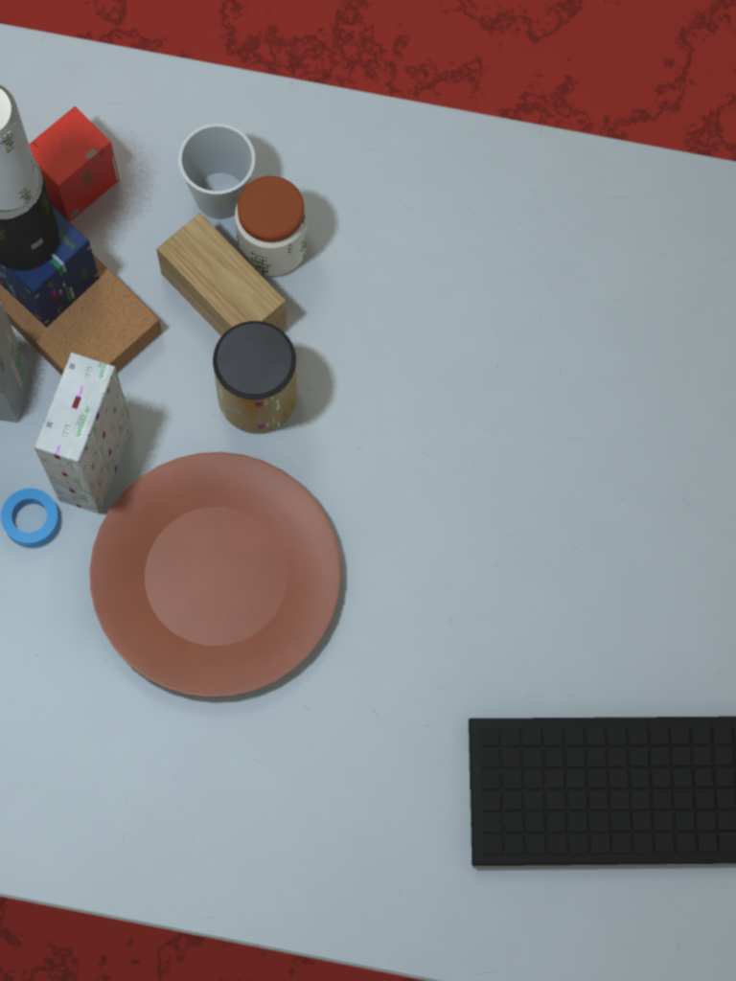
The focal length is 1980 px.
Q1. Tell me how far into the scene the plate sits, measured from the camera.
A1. Approximately 5.9 feet.

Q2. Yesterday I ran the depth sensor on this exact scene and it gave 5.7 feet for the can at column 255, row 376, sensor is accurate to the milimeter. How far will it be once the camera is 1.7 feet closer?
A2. 4 feet.

